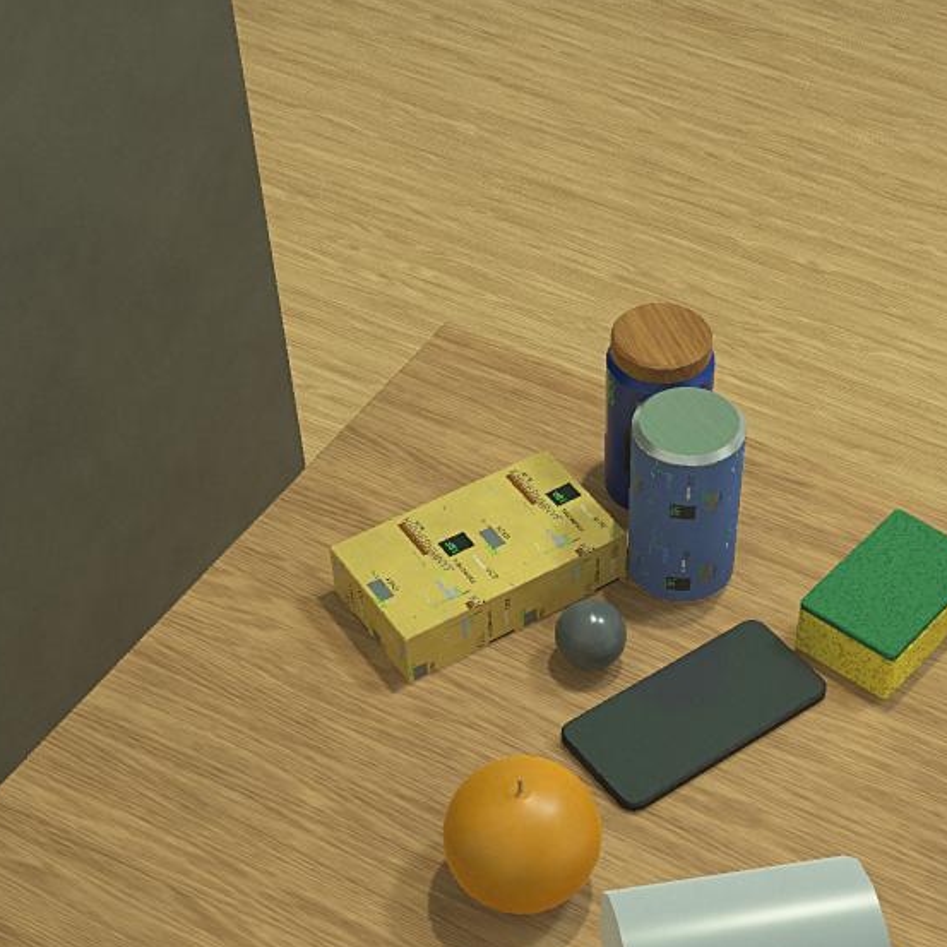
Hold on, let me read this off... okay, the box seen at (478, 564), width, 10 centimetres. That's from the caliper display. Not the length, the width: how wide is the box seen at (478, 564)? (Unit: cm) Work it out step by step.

Physical span = 10.0 cm (as stated)
So the width is 10.0 cm.
